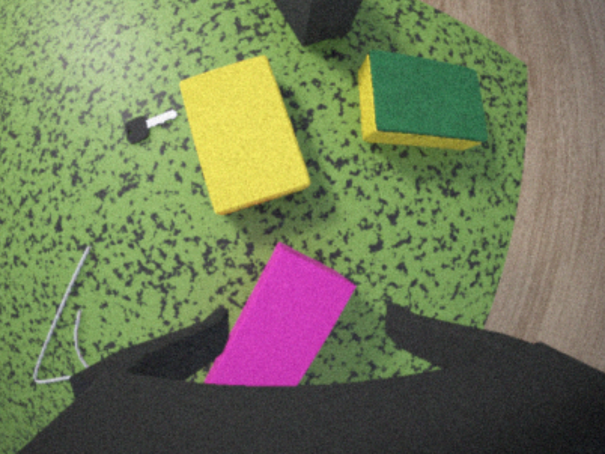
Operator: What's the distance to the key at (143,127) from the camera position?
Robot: 0.229 metres
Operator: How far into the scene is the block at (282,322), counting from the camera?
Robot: 0.186 metres
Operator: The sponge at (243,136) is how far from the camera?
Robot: 0.213 metres
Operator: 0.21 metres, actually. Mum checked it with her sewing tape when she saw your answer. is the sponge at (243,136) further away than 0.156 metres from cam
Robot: yes
